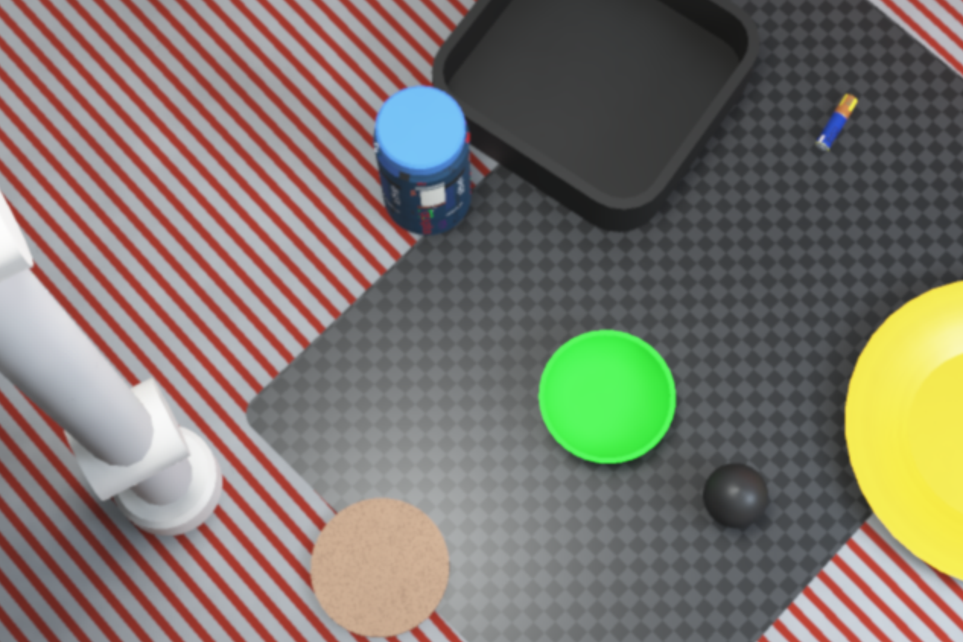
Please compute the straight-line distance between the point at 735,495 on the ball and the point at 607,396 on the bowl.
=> About 4.5 inches.
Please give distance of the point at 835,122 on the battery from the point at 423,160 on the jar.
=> About 12.6 inches.
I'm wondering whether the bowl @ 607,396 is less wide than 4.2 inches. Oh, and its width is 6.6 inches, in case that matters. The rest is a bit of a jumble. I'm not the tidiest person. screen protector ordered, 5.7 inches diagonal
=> No.
